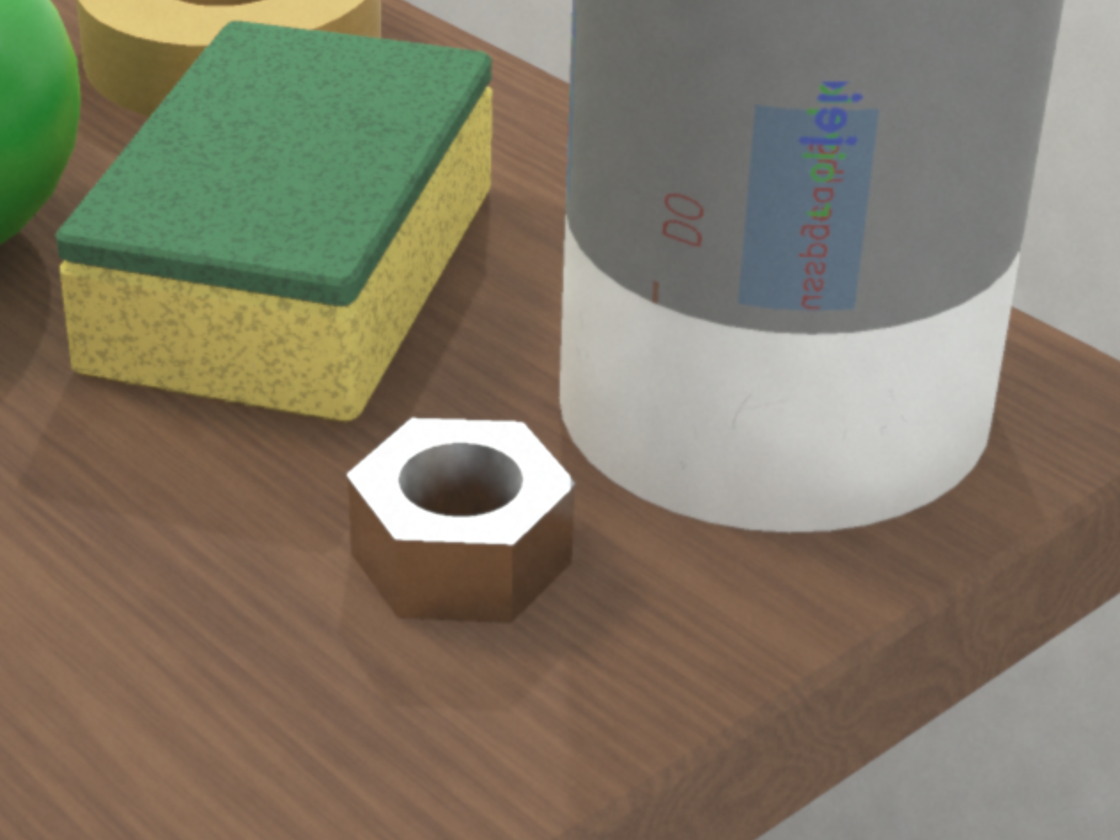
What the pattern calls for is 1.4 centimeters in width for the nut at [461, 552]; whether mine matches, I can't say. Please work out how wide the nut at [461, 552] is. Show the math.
Depth ≈ 39.9 cm
Endpoints: (350, 517), (571, 525)
Size in pixels = √((571 − 350)² + (525 − 517)²) = 221 px
Focal length ≈ 2440 px
Real size = depth × size in pixels / focal length = 39.9 × 221 / 2440 = 3.6 cm
